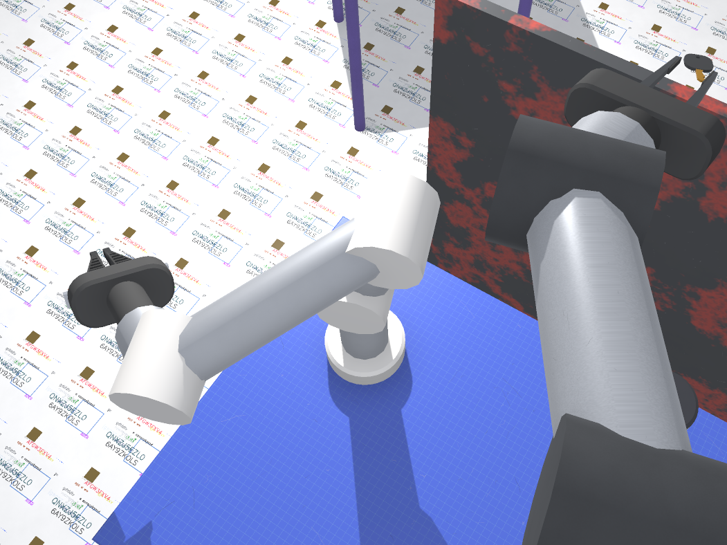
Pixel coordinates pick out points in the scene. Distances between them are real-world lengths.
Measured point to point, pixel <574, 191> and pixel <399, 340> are 46 centimetres apart.
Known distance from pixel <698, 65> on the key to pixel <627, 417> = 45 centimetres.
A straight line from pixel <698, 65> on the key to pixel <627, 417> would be 45 centimetres long.
